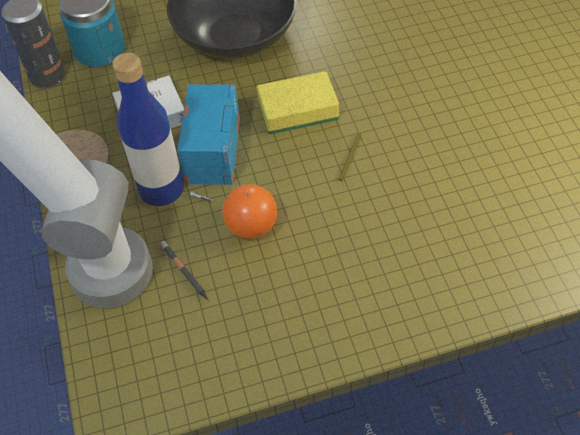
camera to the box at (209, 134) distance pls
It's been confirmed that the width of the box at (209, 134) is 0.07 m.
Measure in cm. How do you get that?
Actual size = 7.0 cm (as stated)
Opposite edges: (180, 131), (237, 137)
Size in pixels = sqrt((237 - 180)^2 + (137 - 131)^2) = 57 px
Focal length ≈ 850 px
Depth = focal length * actual size / size in pixels = 850 * 7.0 / 57 = 104.4 cm
